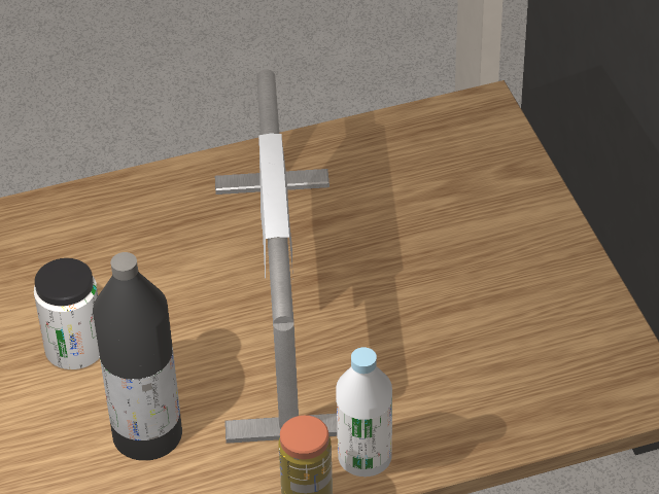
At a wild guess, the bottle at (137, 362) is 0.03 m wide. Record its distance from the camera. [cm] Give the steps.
Physical span ≈ 8.6 cm
Edge pixels: (100, 360), (172, 351)
Span in the image = √((172 − 100)² + (360 − 351)²) = 73 px
Focal length ≈ 1980 px
Depth = focal length × physical span ÷ span in the image = 1980 × 8.6 ÷ 73 = 233.3 cm
